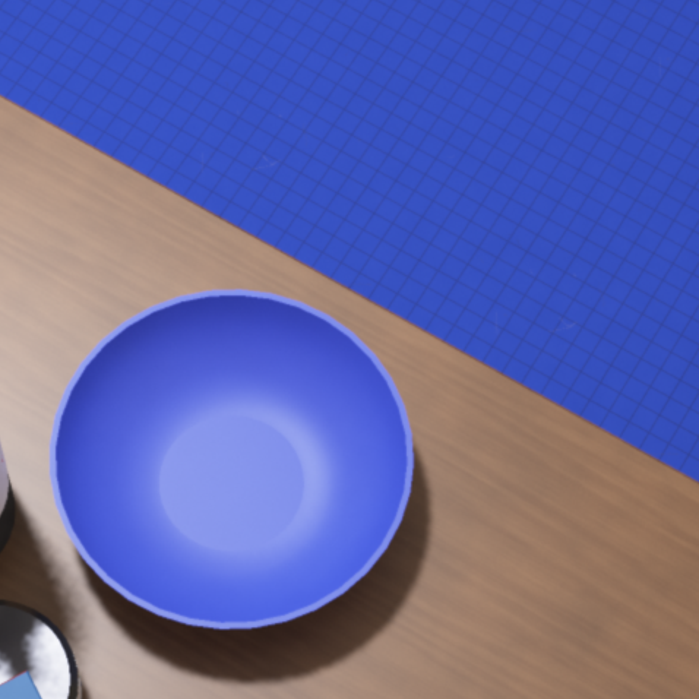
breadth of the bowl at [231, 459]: 17.9 cm
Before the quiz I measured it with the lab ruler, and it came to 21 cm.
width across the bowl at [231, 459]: 21 cm
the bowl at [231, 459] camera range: 139.5 cm
